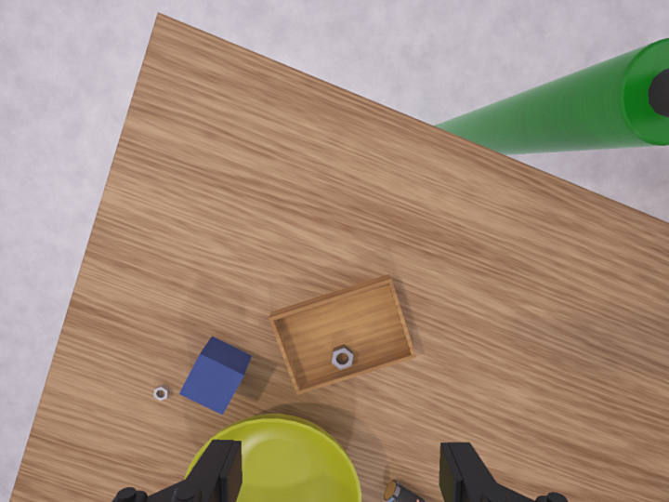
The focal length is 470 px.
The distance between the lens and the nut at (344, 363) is 45.3 cm.
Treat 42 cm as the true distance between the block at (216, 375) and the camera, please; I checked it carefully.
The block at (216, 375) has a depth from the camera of 42 cm.
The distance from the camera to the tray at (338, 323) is 45.6 cm.
